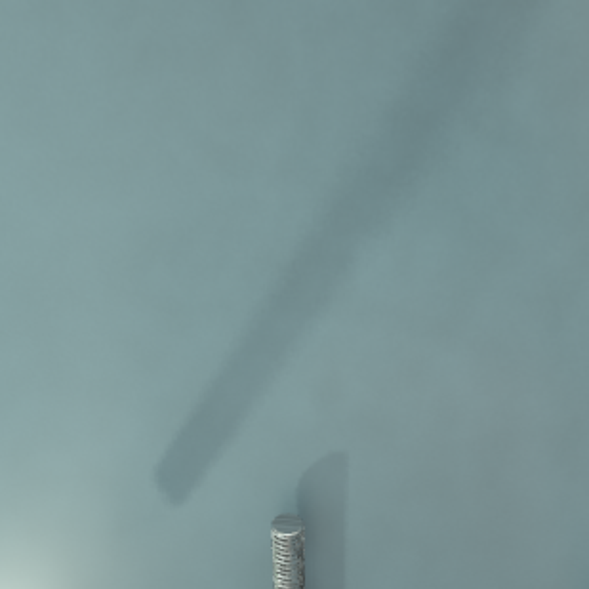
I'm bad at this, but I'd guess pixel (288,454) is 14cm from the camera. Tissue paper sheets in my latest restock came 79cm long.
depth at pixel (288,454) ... 15.9cm
